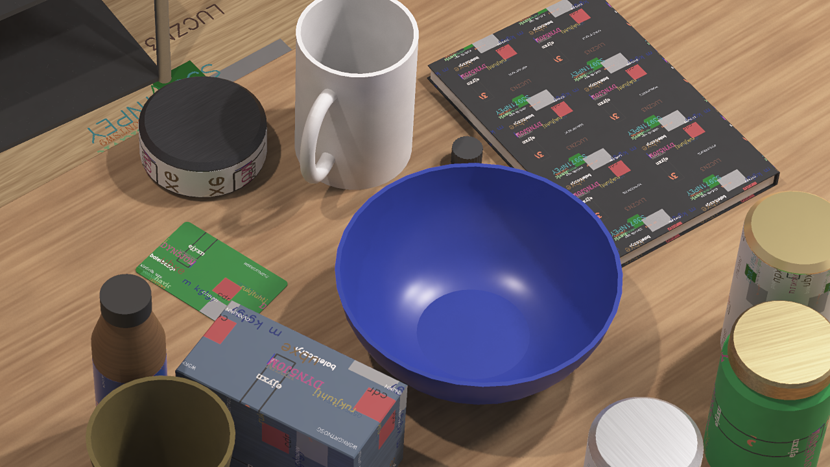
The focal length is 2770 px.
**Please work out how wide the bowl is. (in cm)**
~18 centimetres

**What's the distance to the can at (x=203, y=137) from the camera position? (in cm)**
~183 centimetres

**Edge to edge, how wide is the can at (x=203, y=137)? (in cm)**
~8 centimetres

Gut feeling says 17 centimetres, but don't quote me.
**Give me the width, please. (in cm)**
~8 centimetres

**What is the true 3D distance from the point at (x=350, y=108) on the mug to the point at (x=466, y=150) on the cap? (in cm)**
~10 centimetres

